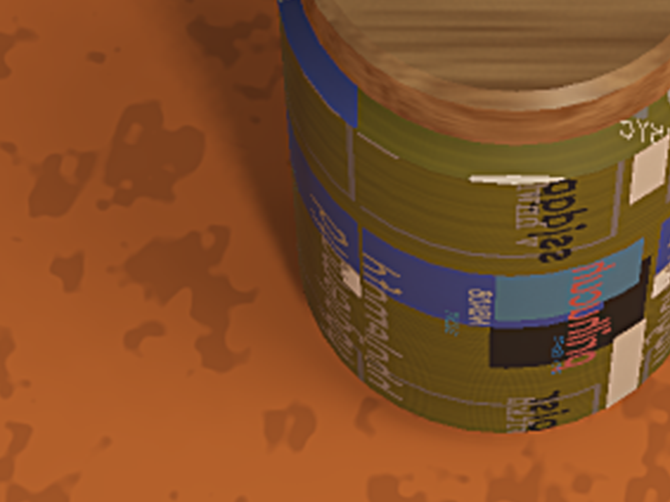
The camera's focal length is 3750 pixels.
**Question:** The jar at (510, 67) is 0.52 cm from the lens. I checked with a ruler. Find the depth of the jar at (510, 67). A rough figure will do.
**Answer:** That 0.52 cm doesn't fit this picture. I'd estimate 0.52 metres.

